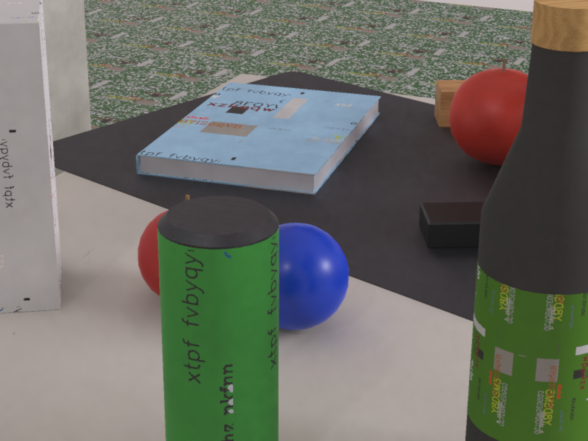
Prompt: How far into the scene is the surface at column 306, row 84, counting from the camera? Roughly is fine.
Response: 120 centimetres

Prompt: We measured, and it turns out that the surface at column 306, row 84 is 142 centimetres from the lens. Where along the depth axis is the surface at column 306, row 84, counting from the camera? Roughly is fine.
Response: 142 centimetres

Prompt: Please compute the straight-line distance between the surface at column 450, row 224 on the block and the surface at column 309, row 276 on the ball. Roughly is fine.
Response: 20 centimetres

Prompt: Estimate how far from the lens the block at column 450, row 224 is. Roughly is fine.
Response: 98 centimetres

